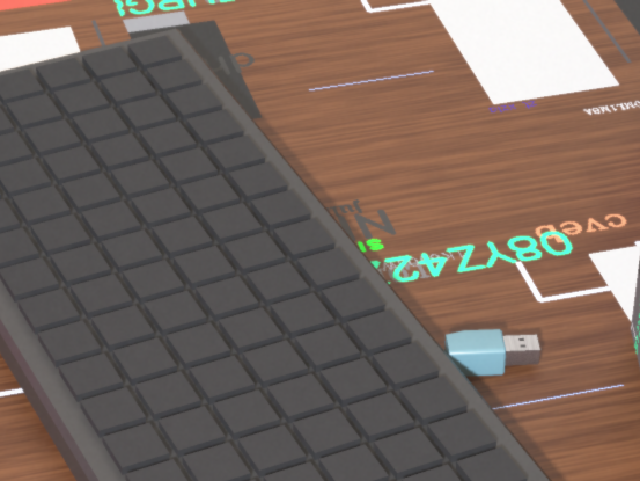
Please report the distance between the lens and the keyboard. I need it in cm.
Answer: 76 cm
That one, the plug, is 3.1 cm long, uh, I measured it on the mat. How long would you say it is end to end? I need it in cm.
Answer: 3.1 cm
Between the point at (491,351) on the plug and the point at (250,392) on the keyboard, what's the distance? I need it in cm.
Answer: 8.4 cm
